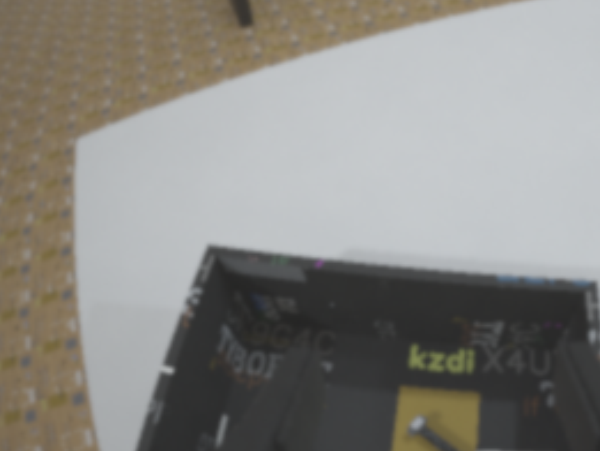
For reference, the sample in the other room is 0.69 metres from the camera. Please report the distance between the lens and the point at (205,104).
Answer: 0.39 metres.
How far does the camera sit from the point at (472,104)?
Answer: 0.34 metres.
